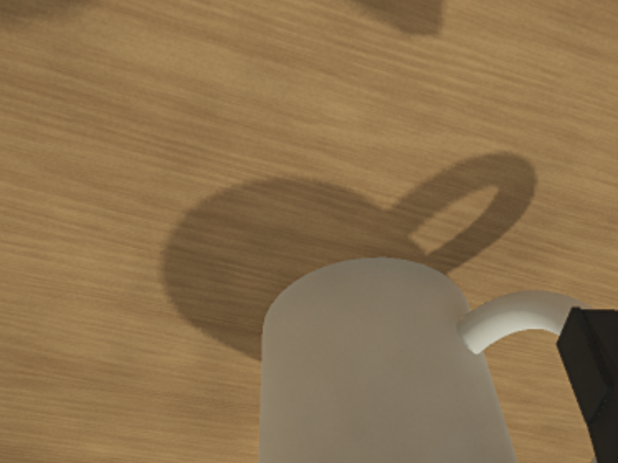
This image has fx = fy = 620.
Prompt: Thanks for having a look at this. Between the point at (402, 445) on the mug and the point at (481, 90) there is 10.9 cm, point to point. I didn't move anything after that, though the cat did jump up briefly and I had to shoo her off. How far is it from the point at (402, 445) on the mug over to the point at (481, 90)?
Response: 10.9 cm

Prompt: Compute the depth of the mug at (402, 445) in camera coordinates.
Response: 17.9 cm

